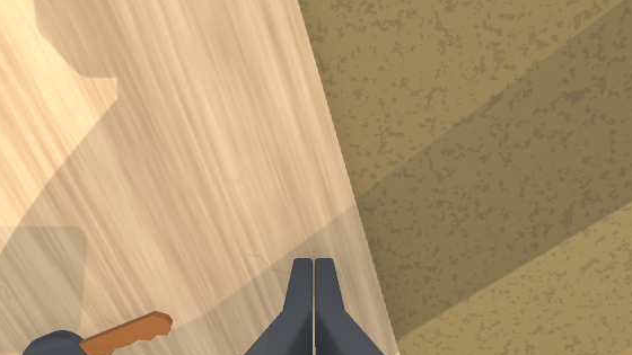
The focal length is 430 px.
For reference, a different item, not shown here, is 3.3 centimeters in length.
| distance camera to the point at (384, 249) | 12.9 centimeters |
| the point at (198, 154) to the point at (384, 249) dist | 6.1 centimeters |
